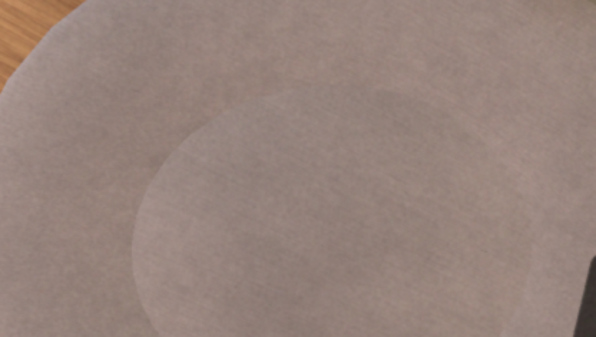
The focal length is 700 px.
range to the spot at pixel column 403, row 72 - 22.3 centimeters
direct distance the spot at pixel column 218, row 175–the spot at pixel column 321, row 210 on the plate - 3.9 centimeters
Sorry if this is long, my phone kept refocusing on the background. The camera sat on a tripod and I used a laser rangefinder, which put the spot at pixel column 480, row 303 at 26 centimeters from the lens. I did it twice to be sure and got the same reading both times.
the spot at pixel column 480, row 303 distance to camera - 26 centimeters
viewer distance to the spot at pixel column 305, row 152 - 23 centimeters
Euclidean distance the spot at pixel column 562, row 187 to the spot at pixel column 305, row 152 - 8.6 centimeters
